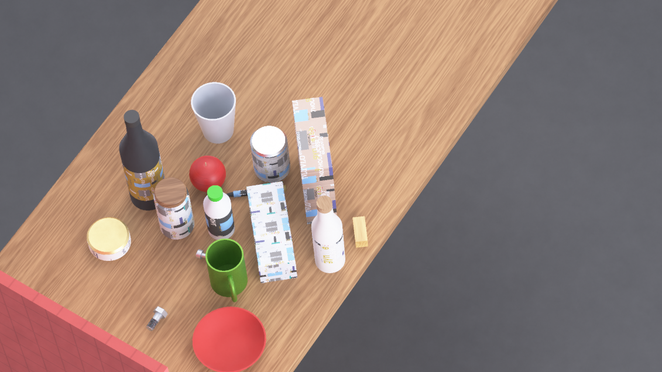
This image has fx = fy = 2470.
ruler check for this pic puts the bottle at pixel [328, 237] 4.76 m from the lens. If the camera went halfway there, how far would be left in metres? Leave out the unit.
2.38
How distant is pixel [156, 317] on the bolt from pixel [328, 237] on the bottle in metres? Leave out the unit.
0.38
